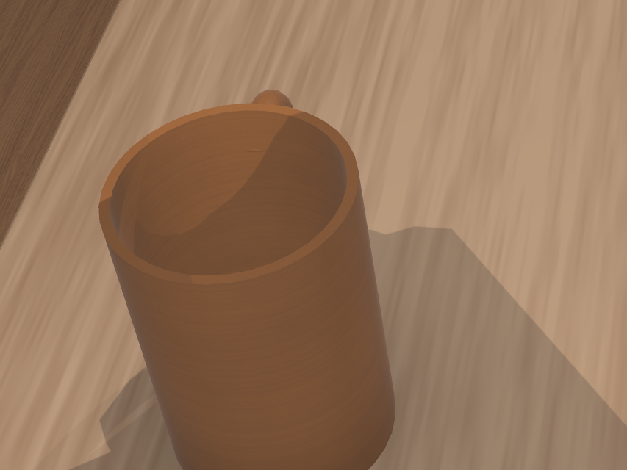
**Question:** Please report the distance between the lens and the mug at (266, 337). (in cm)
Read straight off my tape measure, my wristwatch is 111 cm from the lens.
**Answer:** 40

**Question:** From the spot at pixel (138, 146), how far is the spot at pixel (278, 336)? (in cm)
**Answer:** 7

